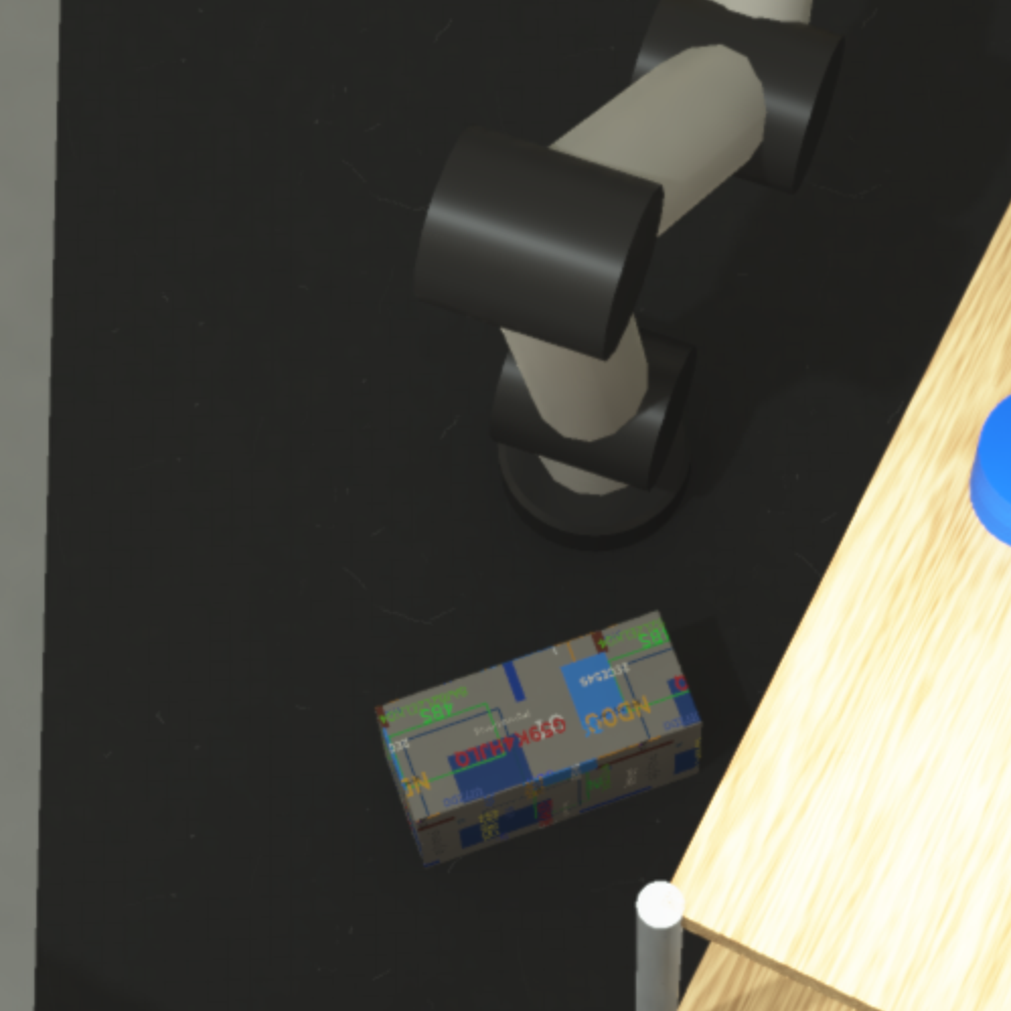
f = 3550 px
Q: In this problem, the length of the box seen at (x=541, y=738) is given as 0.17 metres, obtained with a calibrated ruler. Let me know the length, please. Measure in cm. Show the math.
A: Actual size ≈ 17.0 cm (given)
So the length is 17.0 cm.
